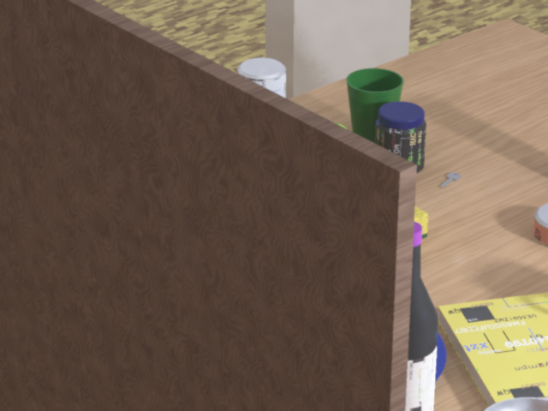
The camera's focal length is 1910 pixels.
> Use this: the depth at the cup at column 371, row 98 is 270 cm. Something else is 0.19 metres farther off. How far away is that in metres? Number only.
2.89
